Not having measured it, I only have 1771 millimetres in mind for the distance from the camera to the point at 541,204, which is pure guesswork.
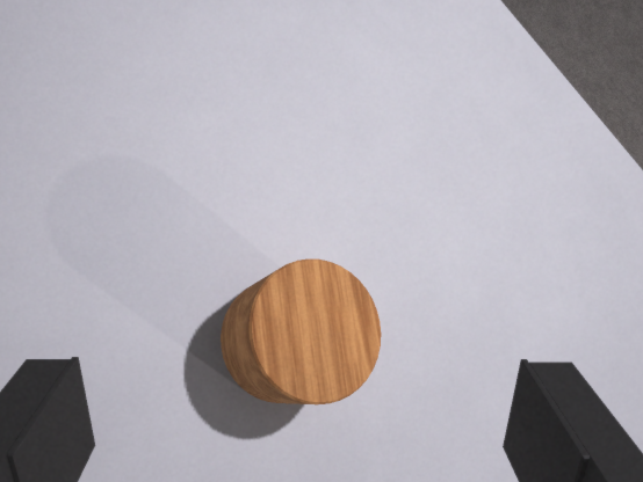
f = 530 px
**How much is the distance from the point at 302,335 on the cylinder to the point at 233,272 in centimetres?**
4.7

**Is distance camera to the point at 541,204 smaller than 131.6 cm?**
yes

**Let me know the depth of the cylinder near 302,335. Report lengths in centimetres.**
16.8

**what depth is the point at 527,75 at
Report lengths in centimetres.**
30.8

